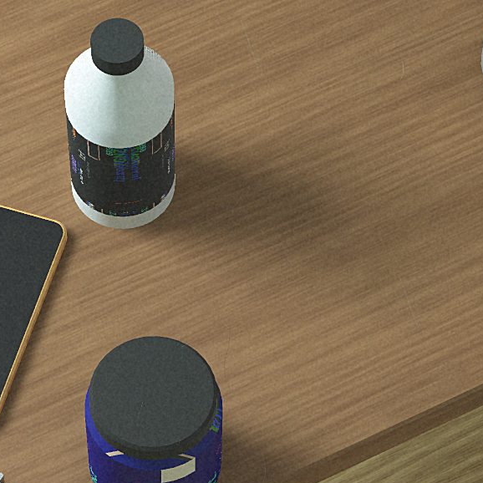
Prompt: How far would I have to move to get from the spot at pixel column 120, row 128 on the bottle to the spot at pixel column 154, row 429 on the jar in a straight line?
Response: About 0.18 meters

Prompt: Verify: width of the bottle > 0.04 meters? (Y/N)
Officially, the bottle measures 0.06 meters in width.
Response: Y

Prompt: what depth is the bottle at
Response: About 1.48 meters

